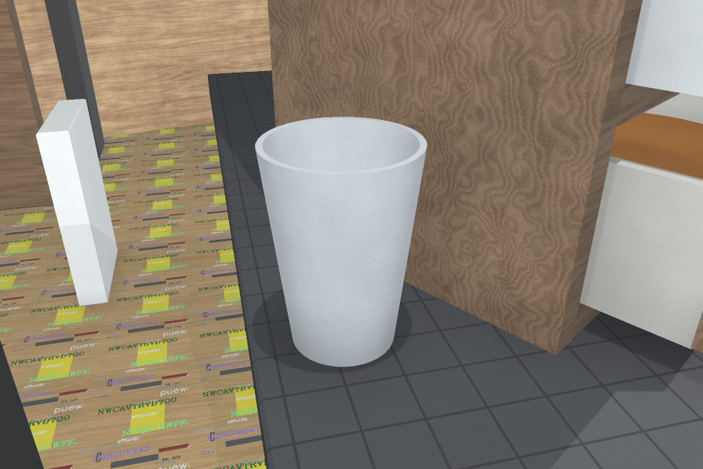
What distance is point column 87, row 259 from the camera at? 172.6 cm
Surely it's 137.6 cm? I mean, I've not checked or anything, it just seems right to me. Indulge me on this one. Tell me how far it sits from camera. 172.6 cm
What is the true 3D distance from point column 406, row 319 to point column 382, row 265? 6.9 cm
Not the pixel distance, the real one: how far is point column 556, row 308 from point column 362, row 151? 11.8 cm
